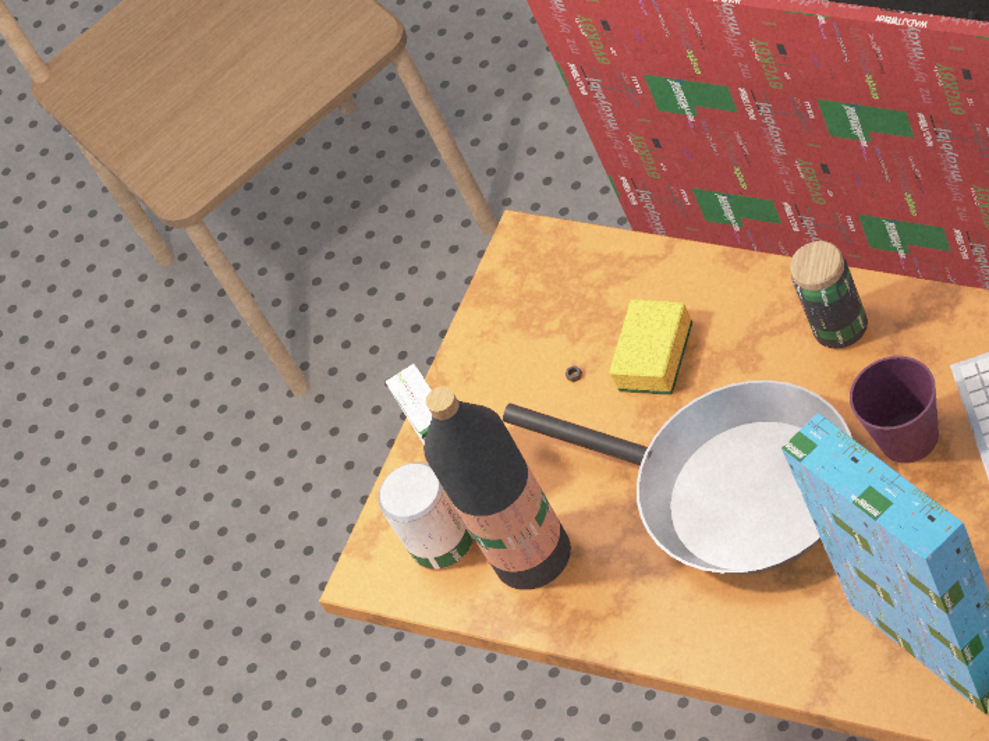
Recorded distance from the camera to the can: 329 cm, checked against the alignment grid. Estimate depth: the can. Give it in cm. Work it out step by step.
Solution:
Distance ≈ 329.0 cm (from the question)
So the depth is 329.0 cm.
